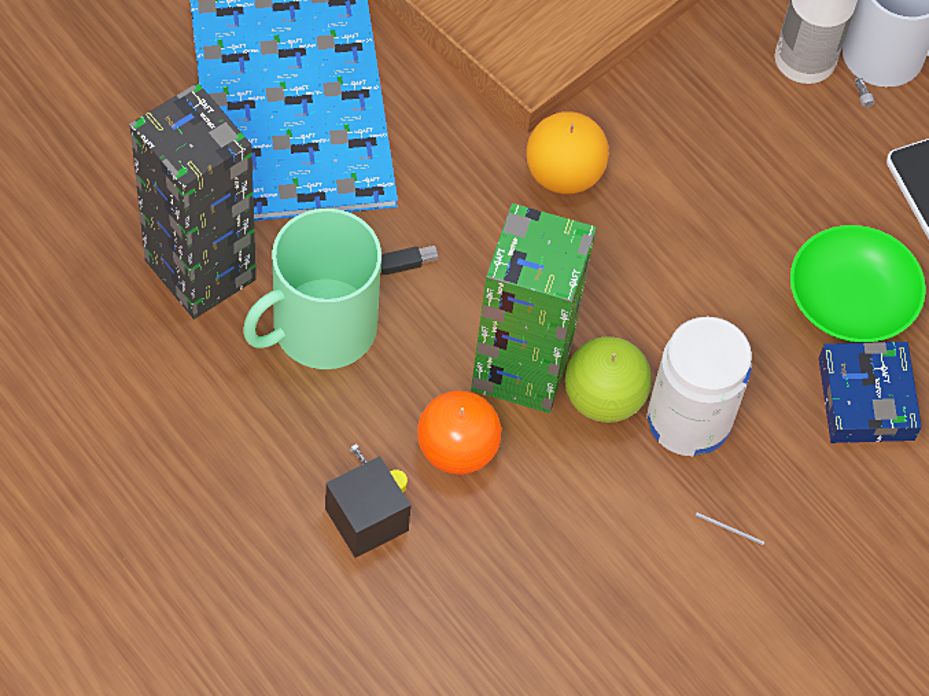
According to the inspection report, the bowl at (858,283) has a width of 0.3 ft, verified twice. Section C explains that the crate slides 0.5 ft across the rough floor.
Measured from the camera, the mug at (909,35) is 5.7 ft away.
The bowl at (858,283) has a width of 0.3 ft.
